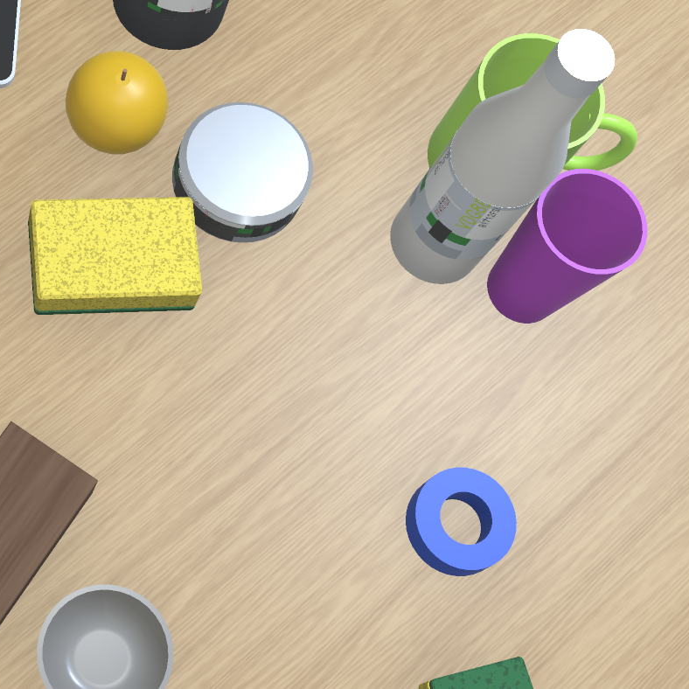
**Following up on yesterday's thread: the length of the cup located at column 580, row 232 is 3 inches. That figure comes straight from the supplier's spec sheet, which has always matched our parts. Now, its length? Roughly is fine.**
The longest visible dimension of the cup located at column 580, row 232 is 3 inches.

